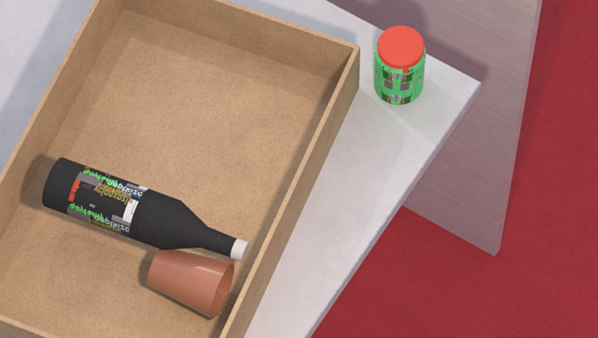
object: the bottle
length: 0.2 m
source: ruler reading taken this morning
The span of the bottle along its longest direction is 0.2 m.
